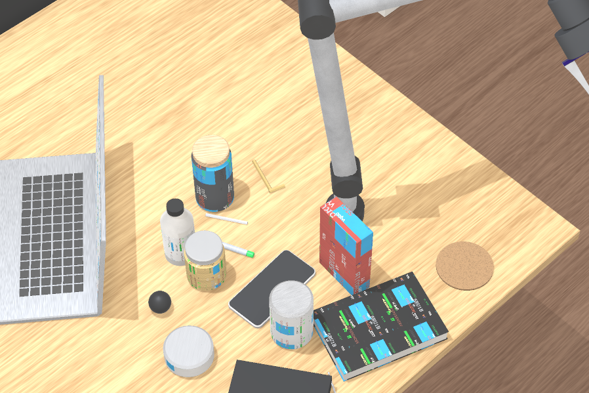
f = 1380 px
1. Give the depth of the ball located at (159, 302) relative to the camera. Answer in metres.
2.38 m
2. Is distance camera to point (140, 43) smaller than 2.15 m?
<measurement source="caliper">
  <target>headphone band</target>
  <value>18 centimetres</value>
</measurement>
no
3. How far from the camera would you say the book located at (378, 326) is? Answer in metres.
2.36 m
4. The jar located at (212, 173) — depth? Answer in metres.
2.44 m
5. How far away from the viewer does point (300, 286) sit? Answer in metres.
2.31 m
